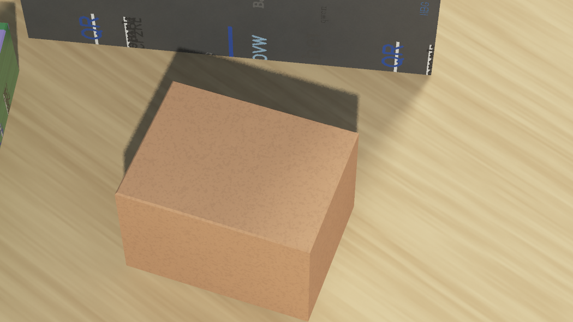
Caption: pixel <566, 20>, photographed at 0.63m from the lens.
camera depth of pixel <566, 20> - 0.63m
